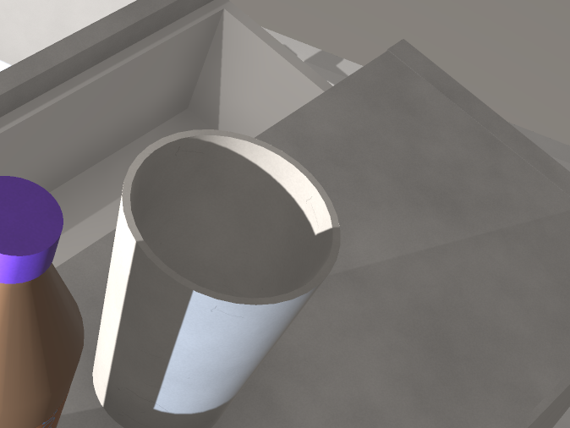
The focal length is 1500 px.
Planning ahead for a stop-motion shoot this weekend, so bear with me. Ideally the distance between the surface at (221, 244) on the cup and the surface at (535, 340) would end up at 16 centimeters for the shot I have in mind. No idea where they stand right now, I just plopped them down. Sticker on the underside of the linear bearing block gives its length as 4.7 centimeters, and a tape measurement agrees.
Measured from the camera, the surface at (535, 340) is 71 centimeters away.
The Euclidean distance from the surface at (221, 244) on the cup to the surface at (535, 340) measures 18 centimeters.
